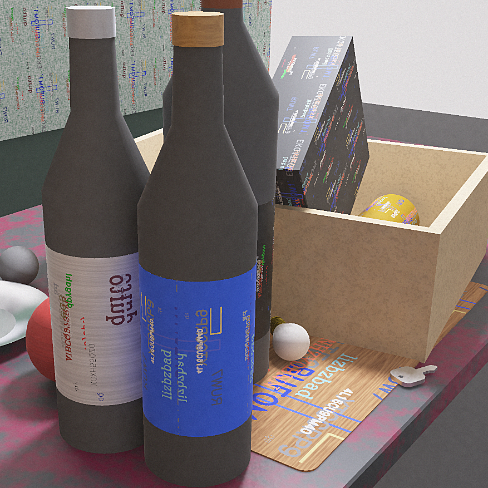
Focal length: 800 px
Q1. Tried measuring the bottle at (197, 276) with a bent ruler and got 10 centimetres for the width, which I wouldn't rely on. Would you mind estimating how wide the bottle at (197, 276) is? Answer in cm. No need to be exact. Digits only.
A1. 7

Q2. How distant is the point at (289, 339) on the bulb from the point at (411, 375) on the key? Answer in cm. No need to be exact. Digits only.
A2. 11

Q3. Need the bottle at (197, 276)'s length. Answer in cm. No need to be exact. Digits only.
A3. 30

